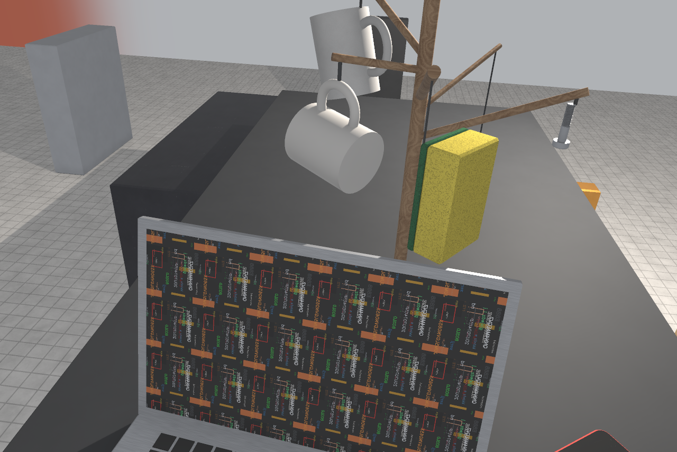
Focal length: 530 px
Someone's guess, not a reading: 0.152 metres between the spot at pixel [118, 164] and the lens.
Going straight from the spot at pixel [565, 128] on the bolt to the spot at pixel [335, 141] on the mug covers 0.214 metres.
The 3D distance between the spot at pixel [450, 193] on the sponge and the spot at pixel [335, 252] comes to 0.106 metres.
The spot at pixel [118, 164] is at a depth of 2.627 metres.
